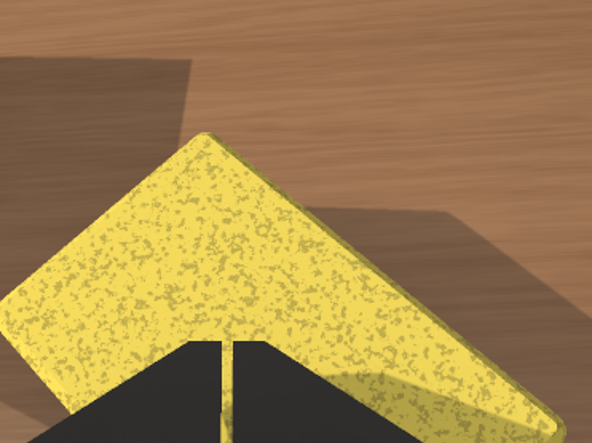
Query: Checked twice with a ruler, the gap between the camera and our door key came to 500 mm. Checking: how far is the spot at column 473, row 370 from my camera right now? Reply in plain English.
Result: 141 mm or so.
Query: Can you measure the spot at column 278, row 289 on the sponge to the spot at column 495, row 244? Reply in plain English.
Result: Around 66 mm, point to point.
